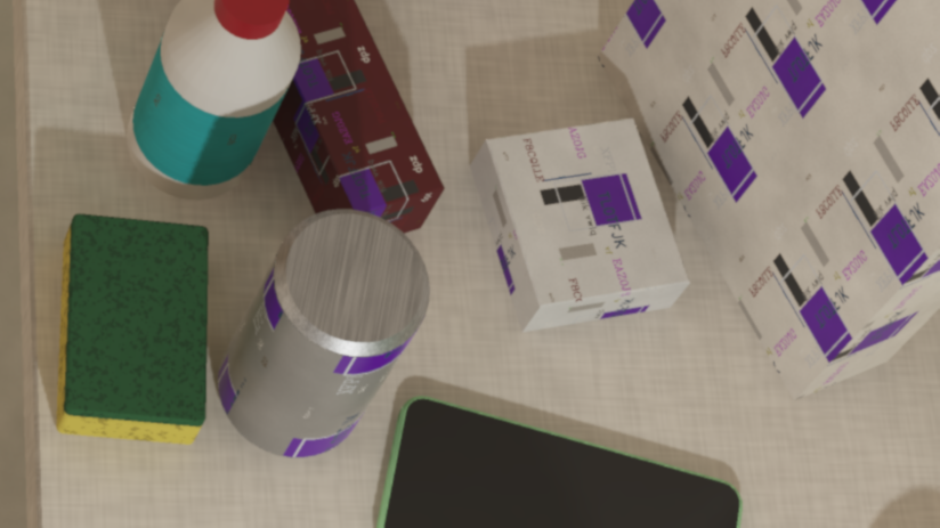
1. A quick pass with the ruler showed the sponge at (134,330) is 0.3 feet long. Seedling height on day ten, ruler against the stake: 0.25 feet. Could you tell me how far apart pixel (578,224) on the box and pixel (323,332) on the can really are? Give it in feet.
0.6 feet.
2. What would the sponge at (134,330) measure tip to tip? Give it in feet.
0.3 feet.
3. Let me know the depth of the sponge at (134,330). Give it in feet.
4.2 feet.
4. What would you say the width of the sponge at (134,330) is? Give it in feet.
0.2 feet.
